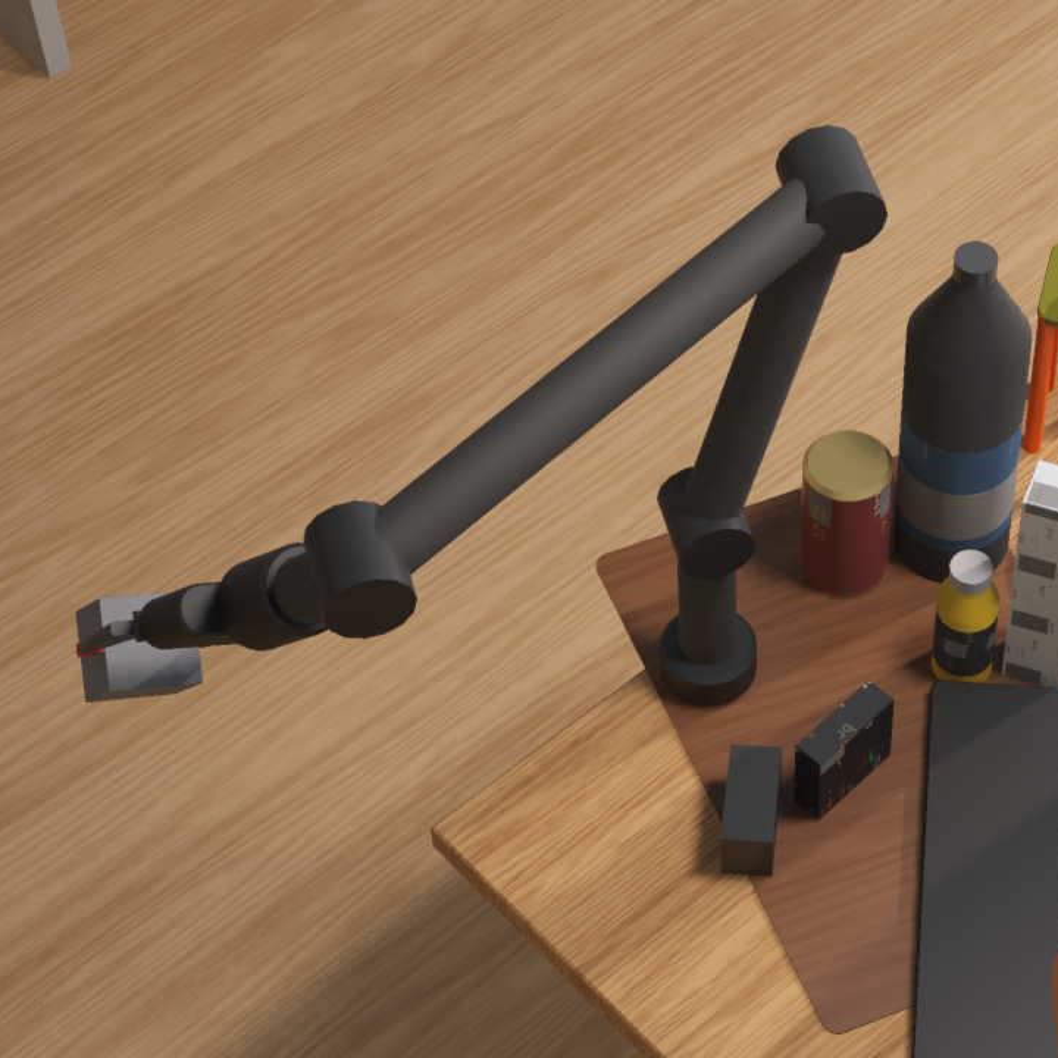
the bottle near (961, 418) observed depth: 2.03 meters
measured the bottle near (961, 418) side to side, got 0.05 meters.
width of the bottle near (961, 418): 0.05 meters
